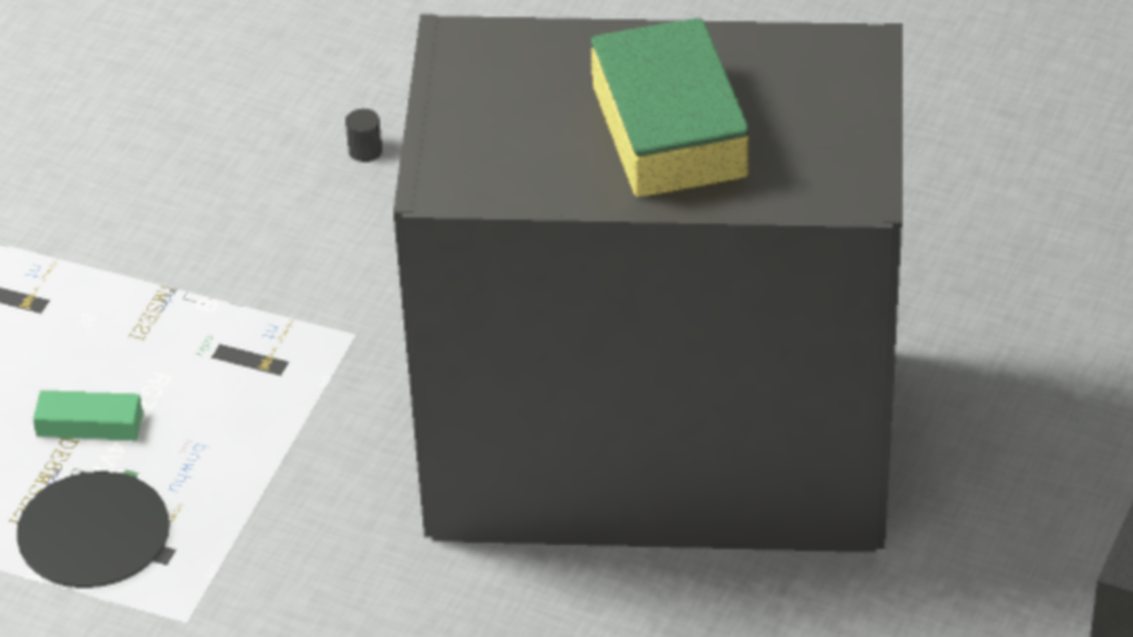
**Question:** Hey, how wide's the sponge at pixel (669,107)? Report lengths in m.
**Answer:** 0.07

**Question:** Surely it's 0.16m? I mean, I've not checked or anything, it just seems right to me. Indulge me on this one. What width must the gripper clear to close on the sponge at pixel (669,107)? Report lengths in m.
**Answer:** 0.07

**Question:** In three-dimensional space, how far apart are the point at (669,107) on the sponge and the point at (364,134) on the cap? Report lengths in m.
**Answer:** 0.47

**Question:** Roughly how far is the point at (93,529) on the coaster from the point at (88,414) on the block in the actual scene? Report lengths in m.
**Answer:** 0.09

